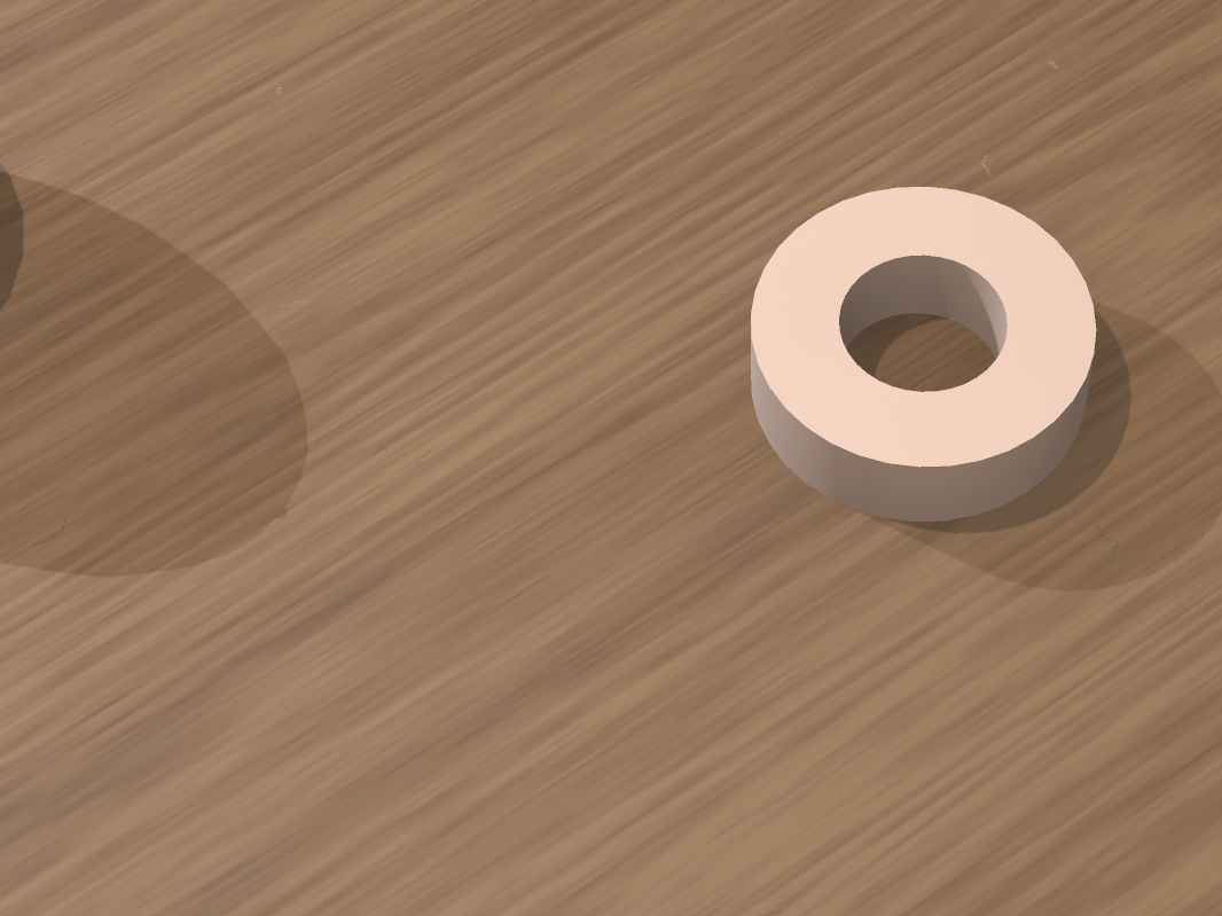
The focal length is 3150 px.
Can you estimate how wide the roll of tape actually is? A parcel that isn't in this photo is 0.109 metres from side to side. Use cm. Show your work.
Distance ≈ 59.4 cm
Edges: (751, 354), (1093, 354)
Size in the image = 1093 − 751 = 342 px
Physical size = distance × size in the image / focal length = 59.4 × 342 / 3150 = 6.4 cm
